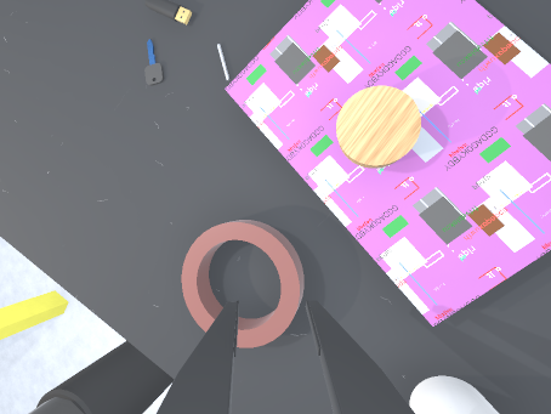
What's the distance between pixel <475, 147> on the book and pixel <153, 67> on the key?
It's about 28.5 cm.

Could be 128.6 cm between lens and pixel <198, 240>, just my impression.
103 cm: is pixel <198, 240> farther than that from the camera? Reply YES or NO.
NO

